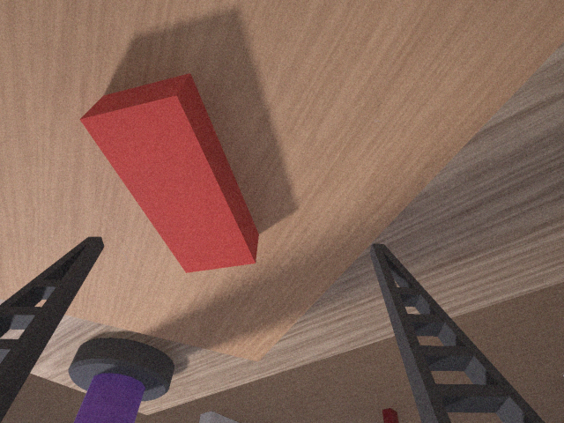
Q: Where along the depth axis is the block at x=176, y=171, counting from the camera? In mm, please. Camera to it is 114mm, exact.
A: 114mm.
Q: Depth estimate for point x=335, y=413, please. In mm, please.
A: Around 1898mm.
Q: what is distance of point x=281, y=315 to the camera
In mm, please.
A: Around 201mm.
